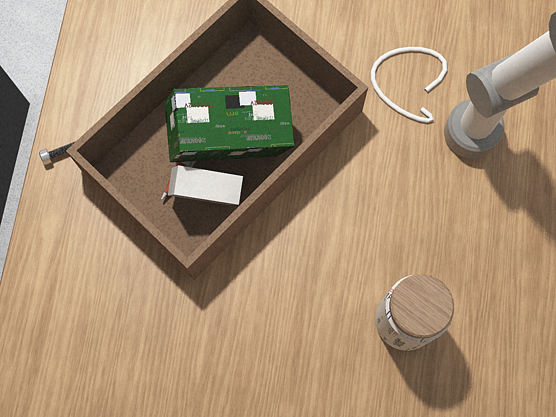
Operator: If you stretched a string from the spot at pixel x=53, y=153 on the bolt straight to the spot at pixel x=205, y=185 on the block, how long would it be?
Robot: approximately 20.9 cm
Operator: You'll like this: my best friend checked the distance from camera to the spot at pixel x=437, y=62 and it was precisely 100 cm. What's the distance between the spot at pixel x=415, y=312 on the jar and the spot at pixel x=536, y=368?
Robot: approximately 19.9 cm
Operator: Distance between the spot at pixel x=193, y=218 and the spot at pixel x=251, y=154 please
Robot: approximately 10.2 cm
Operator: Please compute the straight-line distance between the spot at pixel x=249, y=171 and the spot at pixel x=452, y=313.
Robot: approximately 30 cm
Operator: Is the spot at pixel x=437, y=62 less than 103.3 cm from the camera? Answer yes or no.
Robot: yes
